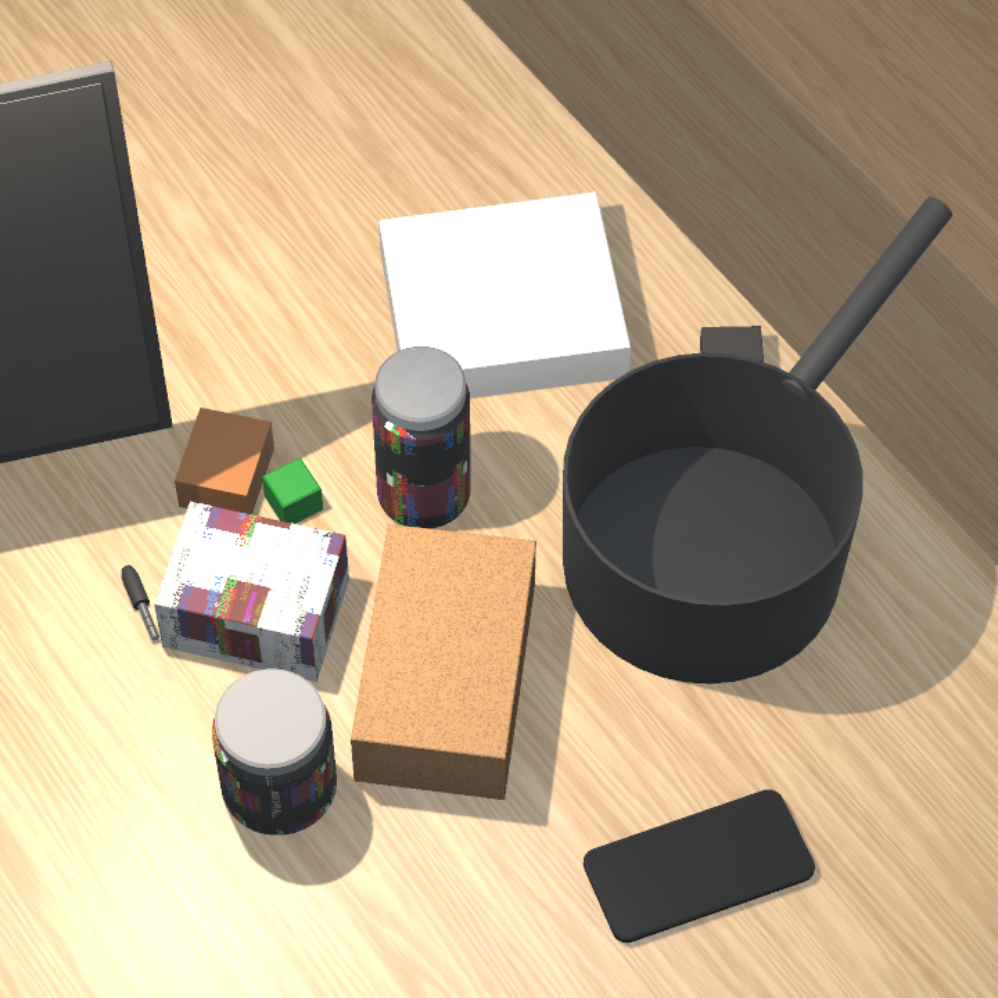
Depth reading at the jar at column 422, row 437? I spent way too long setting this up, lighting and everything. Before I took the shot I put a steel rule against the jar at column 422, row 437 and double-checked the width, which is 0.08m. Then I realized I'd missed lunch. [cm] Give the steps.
Physical span = 8.0 cm (as stated)
Endpoints: (375, 438), (469, 437)
Span in the image = √((469 - 375)² + (438 - 437)²) = 94 px
Focal length ≈ 2920 px
Depth = focal length × physical span / span in the image = 2920 × 8.0 / 94 = 248.5 cm
